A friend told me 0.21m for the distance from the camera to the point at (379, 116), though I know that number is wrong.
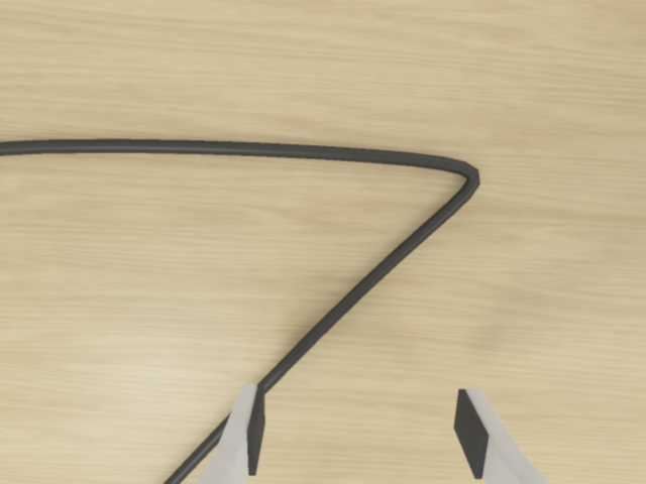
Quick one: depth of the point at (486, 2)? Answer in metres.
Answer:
0.158m
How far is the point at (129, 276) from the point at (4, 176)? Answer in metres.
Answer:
0.062m
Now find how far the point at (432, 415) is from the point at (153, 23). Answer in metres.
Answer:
0.195m
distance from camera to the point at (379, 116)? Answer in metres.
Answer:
0.165m
